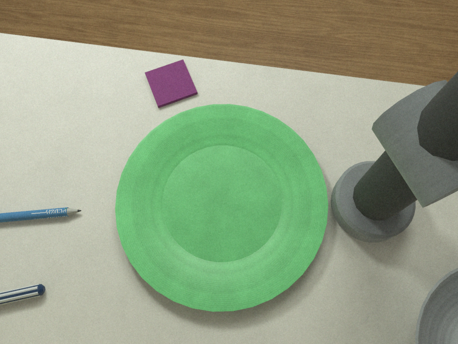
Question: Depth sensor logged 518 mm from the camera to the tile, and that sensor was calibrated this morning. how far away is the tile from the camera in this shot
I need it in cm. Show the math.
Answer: Depth = 51.8 cm (as stated)
So the depth is 51.8 cm.
